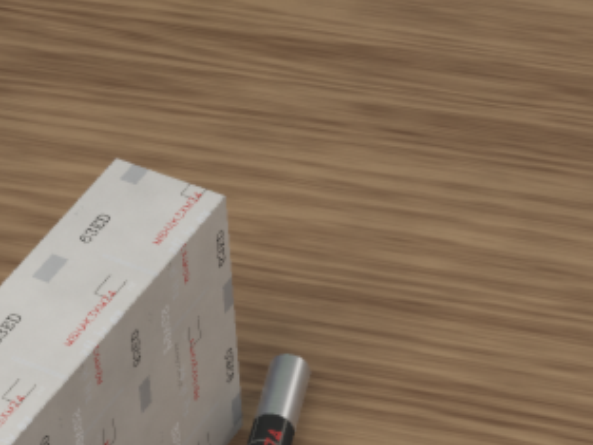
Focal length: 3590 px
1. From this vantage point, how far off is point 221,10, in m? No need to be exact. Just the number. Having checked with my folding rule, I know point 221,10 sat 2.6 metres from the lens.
2.6
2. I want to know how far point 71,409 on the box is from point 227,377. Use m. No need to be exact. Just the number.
0.2
